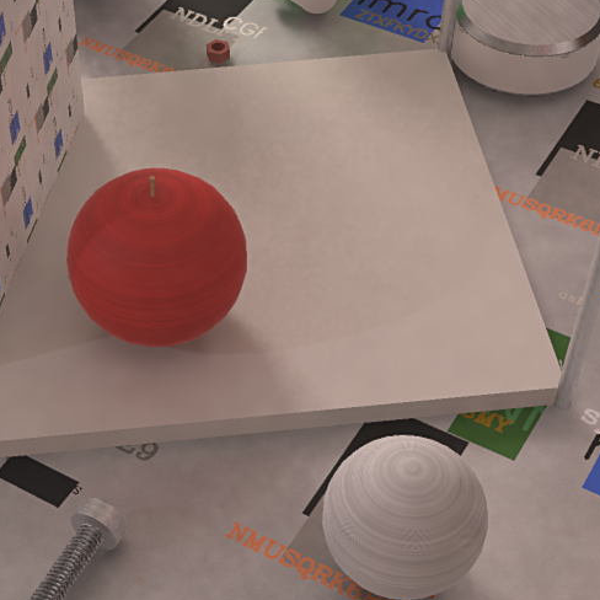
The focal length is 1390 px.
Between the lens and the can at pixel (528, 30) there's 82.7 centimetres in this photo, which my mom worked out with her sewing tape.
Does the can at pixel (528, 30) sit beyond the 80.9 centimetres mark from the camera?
yes
